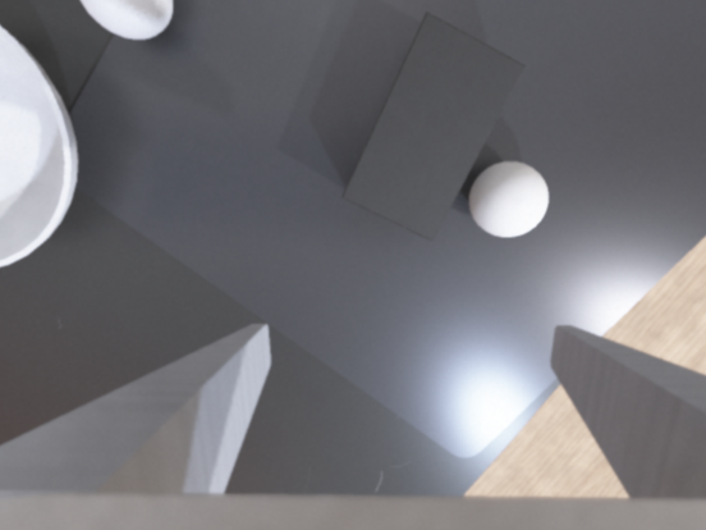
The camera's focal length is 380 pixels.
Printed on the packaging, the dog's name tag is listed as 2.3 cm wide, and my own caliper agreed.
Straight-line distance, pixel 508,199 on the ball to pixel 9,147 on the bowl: 28 cm.
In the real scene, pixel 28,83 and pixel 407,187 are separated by 21 cm, point to point.
